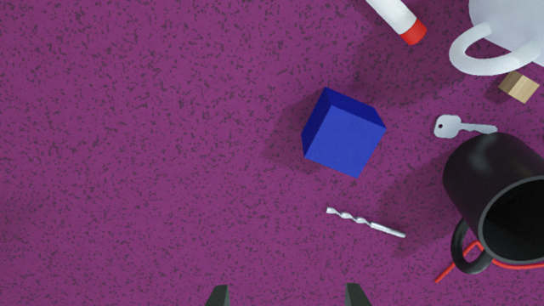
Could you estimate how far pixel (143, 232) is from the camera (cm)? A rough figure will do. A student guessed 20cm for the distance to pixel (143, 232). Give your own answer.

Approximately 43cm

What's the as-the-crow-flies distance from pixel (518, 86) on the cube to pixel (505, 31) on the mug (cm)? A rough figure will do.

Approximately 7cm

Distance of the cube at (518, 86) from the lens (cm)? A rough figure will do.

Approximately 34cm

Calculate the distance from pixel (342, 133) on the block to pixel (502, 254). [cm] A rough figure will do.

Approximately 16cm

